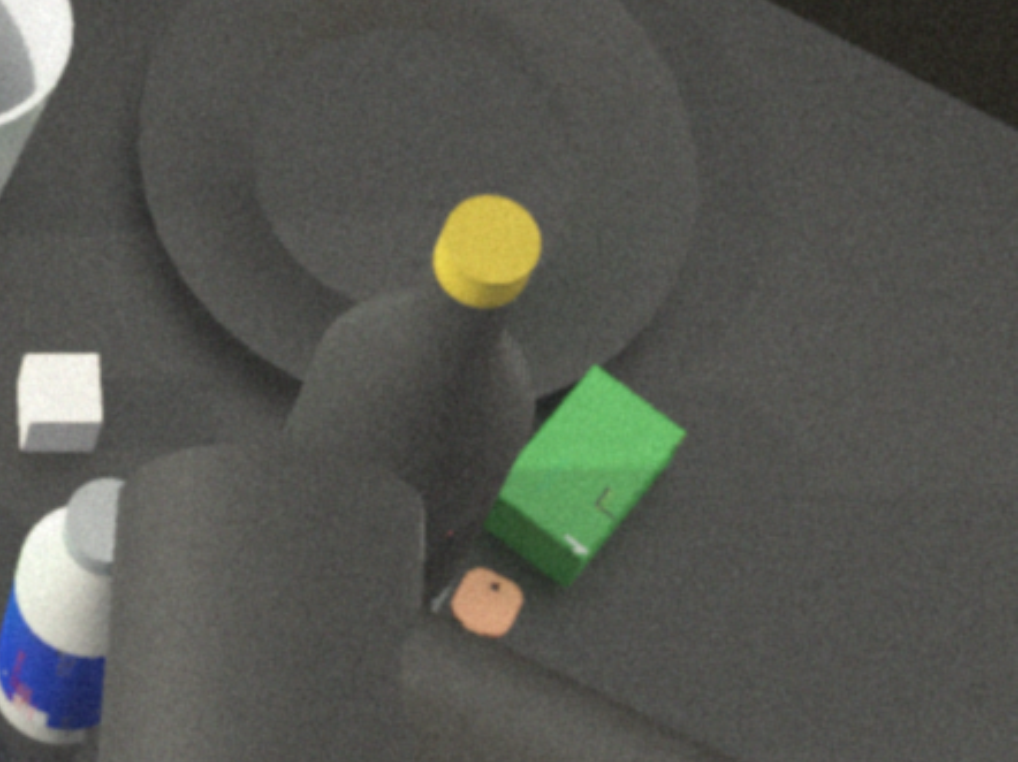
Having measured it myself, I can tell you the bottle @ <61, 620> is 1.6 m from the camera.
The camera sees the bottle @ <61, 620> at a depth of 1.6 m.
